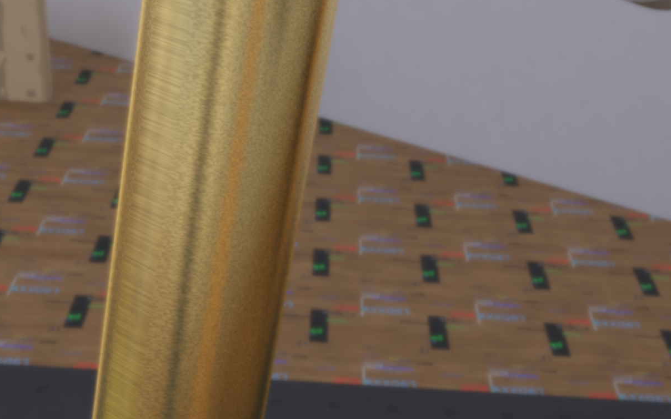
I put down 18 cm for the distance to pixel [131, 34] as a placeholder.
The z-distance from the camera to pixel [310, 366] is 206 cm.
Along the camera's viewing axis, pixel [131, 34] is 331 cm out.
